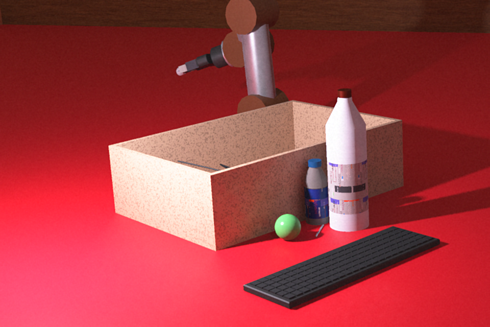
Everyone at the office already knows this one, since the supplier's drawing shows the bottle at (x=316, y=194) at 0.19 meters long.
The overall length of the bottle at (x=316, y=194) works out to 0.19 meters.
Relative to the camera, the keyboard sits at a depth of 2.47 meters.
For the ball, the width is 0.07 meters.
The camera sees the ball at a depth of 2.69 meters.
